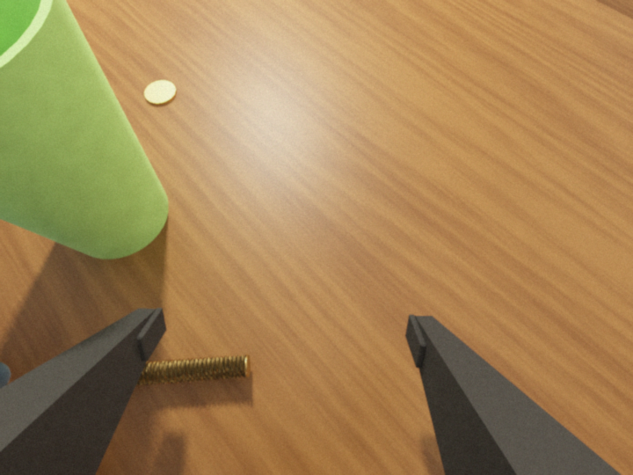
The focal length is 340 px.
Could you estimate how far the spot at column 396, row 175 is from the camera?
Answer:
Approximately 0.202 metres.
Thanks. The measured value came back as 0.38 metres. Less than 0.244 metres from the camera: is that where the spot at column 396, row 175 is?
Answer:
No.
